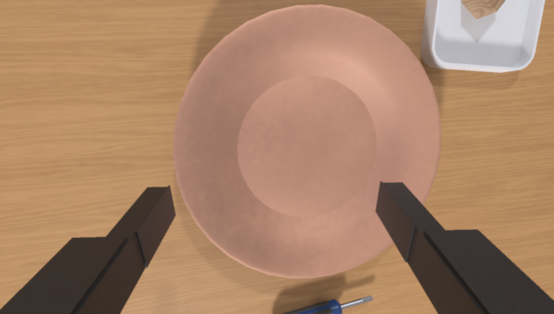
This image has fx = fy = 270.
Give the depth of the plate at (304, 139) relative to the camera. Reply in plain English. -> About 0.221 m from the camera.
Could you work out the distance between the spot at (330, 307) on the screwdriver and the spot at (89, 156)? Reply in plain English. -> The distance is about 0.237 m.
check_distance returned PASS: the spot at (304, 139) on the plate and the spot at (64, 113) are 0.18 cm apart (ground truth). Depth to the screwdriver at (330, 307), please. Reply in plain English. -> 0.243 m.
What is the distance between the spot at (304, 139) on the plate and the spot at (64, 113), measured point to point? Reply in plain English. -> Roughly 0.18 m. The 0.18 cm figure must have the wrong number or unit.
